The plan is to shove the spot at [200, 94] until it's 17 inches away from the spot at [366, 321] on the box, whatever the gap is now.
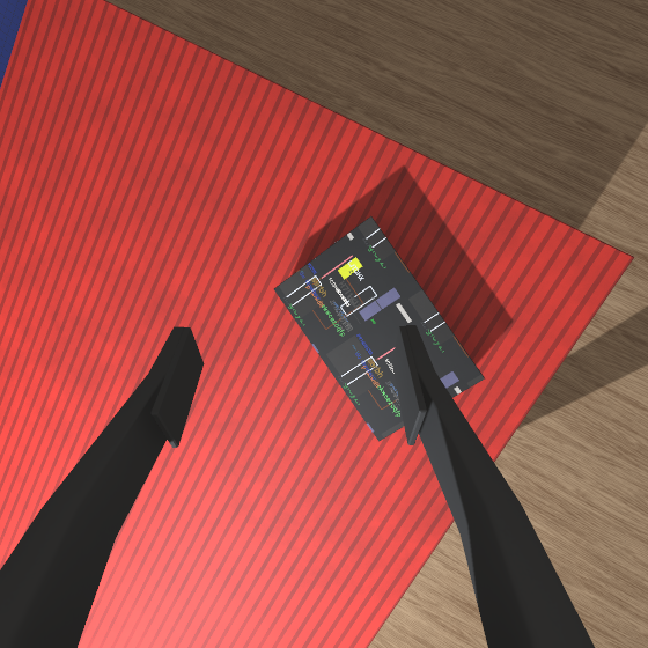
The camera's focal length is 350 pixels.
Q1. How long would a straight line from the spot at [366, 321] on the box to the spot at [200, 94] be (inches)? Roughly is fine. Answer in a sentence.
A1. The segment joining the spot at [366, 321] on the box and the spot at [200, 94] has a length of 13 inches.

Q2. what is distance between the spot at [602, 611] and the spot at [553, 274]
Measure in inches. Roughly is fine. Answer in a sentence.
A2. The spot at [602, 611] and the spot at [553, 274] are 53 inches apart.

